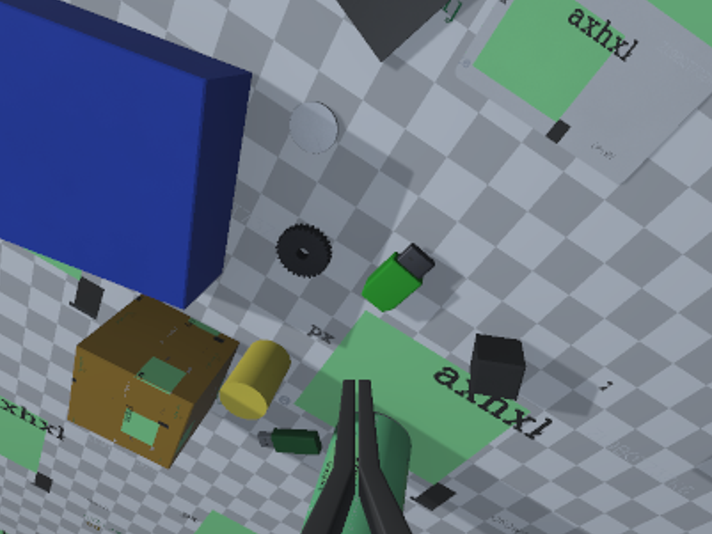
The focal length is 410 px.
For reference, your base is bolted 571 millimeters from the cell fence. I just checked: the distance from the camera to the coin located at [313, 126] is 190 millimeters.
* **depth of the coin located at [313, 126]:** 190 millimeters
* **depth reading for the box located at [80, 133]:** 176 millimeters
